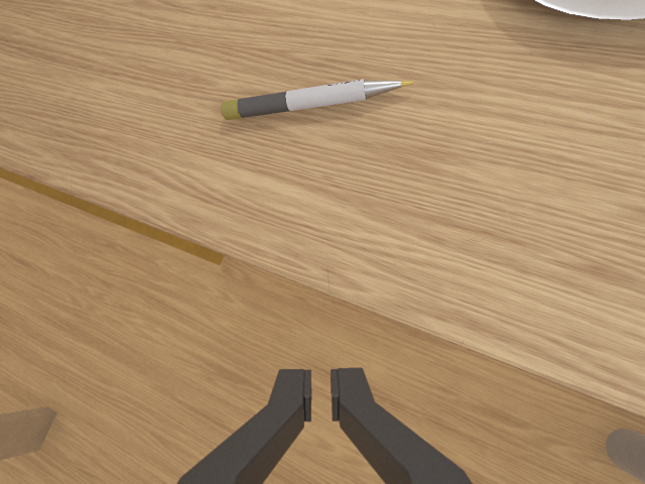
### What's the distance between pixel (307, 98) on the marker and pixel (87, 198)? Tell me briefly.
About 20.9 cm.

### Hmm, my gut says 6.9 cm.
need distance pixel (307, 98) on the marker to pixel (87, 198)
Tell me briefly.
Somewhere around 20.9 cm.

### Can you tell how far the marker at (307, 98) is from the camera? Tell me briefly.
Estimated at 29.3 cm.

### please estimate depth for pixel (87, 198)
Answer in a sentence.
Its depth is about 34 cm.

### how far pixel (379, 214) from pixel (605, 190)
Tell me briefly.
~13.6 cm

